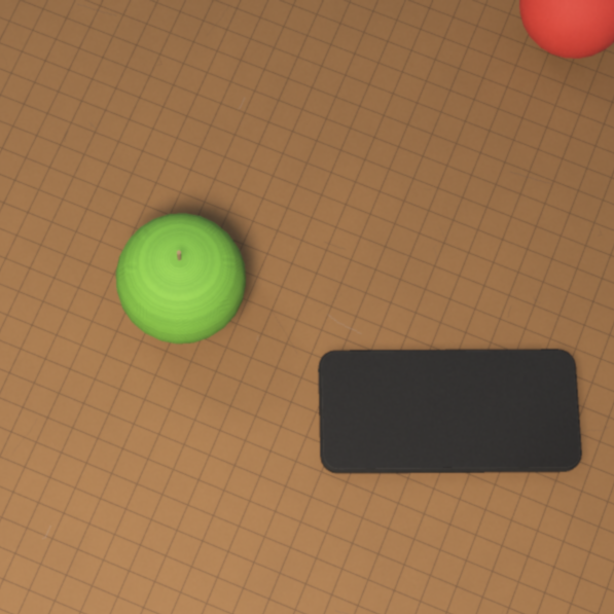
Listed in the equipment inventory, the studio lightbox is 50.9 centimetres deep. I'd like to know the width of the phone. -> 7.6 centimetres
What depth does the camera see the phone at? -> 87.7 centimetres
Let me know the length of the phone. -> 15.8 centimetres
